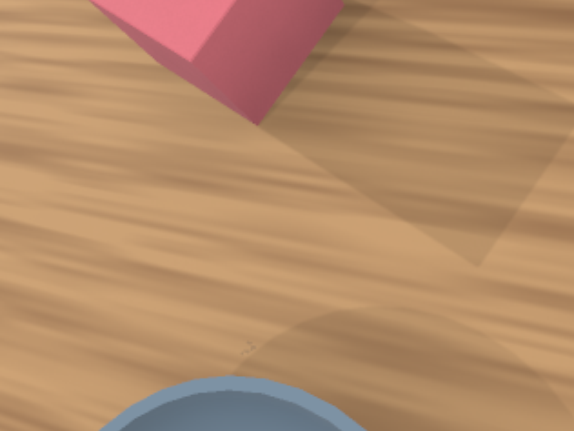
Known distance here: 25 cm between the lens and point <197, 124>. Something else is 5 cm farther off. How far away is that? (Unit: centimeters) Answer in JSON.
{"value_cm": 30}

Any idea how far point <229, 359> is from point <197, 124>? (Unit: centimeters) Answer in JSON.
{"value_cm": 6.6}

